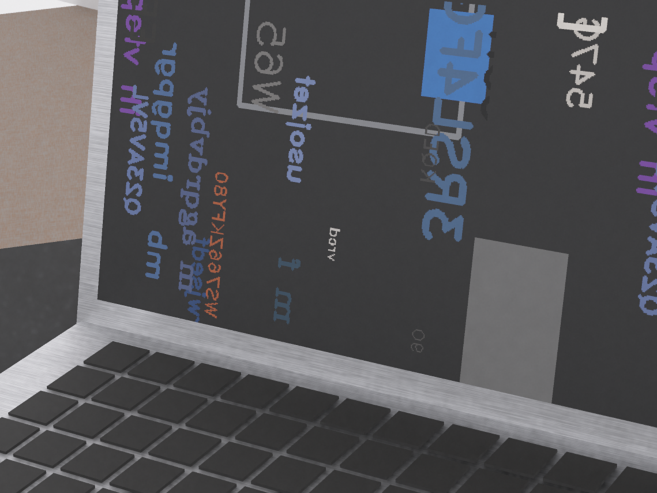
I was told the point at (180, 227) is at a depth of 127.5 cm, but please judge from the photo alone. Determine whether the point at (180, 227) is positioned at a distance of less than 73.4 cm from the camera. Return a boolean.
True
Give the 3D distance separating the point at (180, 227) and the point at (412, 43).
10.9 cm.
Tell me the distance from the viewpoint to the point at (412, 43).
53.5 cm.
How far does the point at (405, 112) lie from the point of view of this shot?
53.9 cm.
